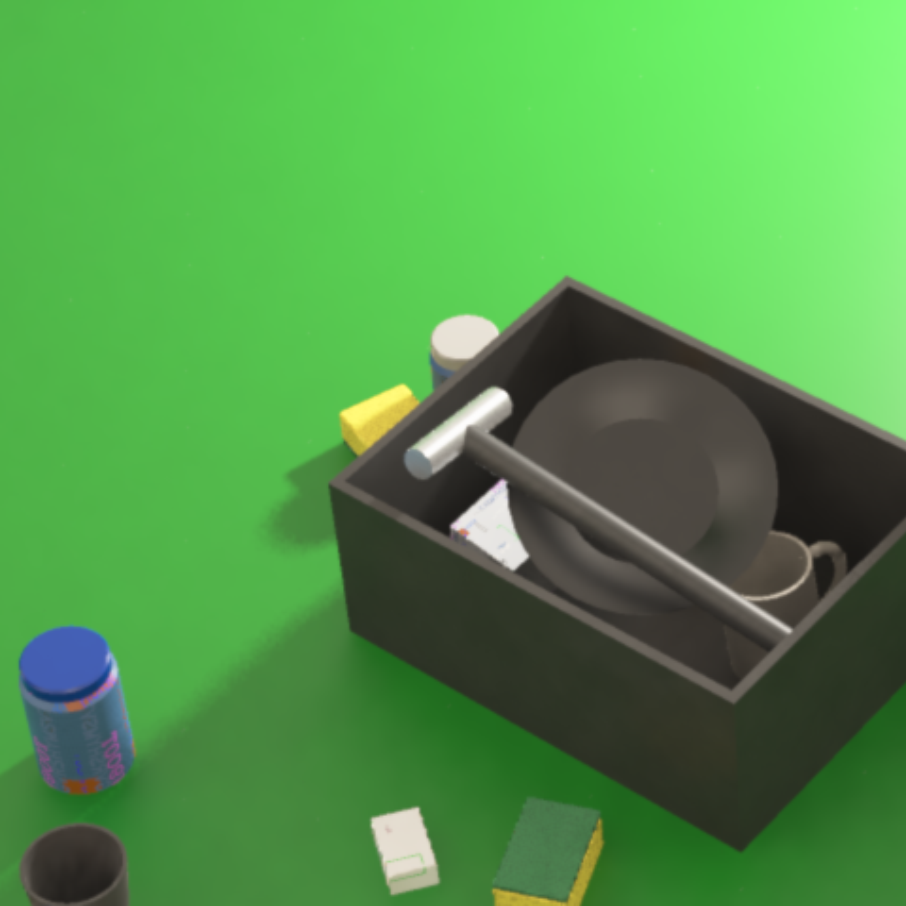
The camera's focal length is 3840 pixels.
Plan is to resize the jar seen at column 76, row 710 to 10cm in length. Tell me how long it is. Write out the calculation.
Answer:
Distance ≈ 300.7 cm
Edges: (56, 630), (95, 791)
Span in pixels = √((95 − 56)² + (791 − 630)²) = 166 px
Physical span = distance × span in pixels / focal length = 300.7 × 166 / 3840 = 13.0 cm
